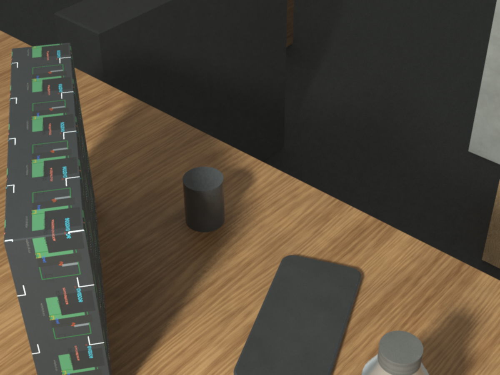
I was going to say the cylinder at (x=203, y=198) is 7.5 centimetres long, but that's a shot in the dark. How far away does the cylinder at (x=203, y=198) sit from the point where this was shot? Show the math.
Real size ≈ 6.5 cm
Edge pixels: (202, 166), (206, 231)
Size in pixels = √((206 − 202)² + (231 − 166)²) = 65 px
Focal length ≈ 830 px
Depth = focal length × real size ÷ size in pixels = 830 × 6.5 ÷ 65 = 83.0 cm
